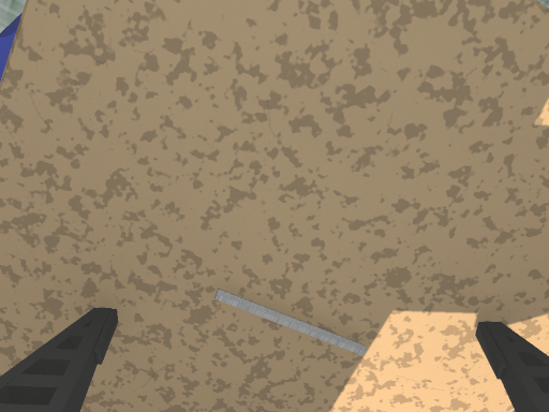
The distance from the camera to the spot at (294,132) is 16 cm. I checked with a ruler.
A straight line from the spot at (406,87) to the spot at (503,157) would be 3.8 cm long.
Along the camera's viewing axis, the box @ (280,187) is 16.8 cm out.
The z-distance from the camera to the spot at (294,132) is 16 cm.
